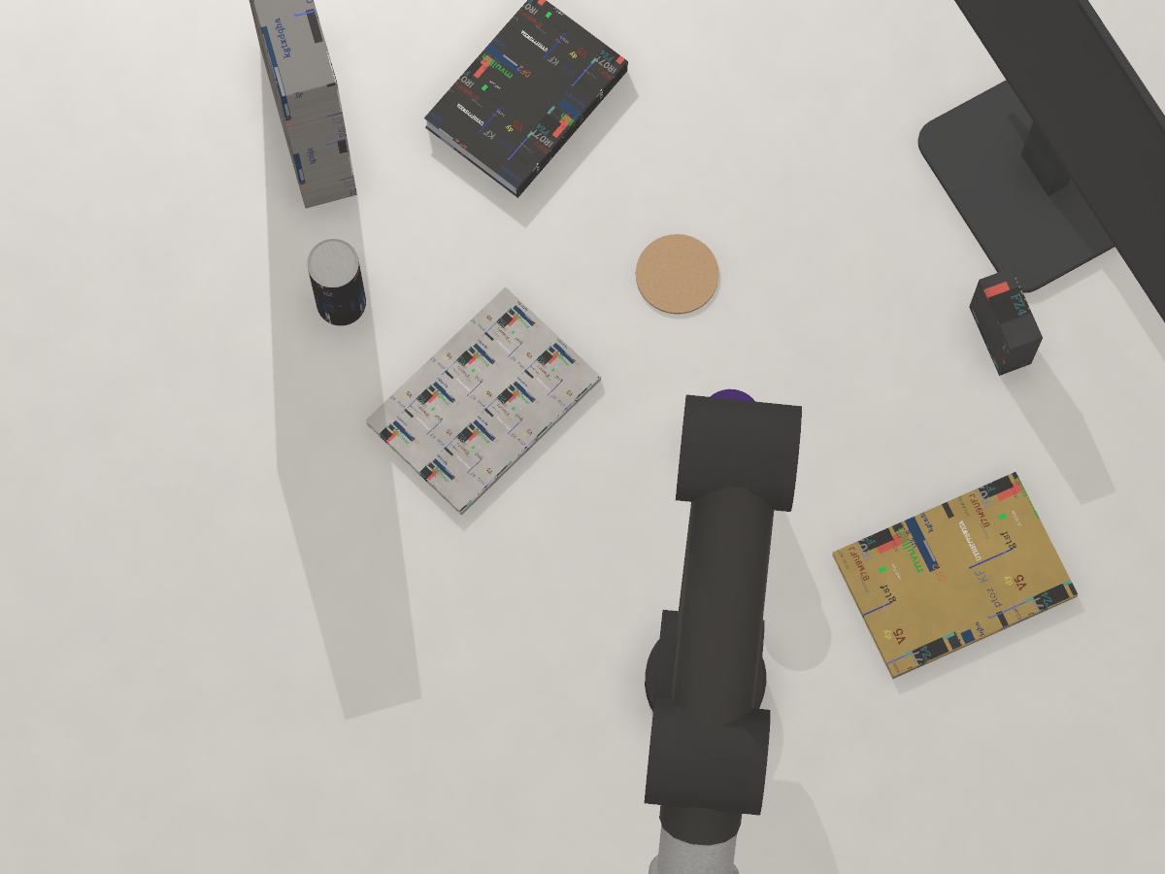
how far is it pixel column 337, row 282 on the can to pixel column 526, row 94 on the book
0.33 meters
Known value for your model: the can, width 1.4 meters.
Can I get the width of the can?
About 0.05 meters, going by the photo. Is 1.4 meters a typo?
